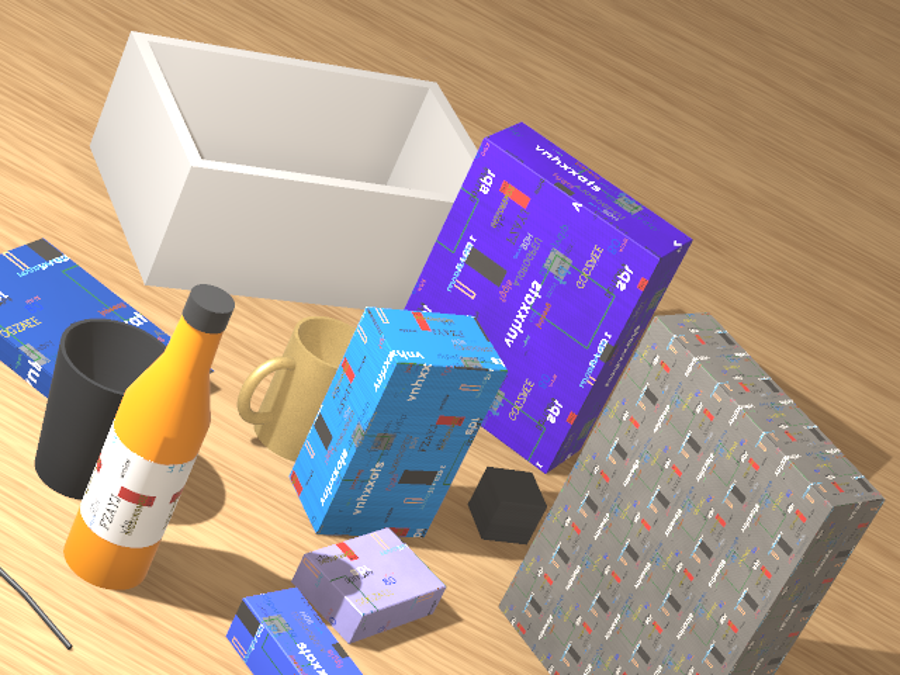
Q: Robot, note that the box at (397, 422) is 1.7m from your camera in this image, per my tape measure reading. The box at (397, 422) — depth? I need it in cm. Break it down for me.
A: Depth ≈ 170.0 cm (as stated)
No estimate is needed, so the answer is 170.0 cm.
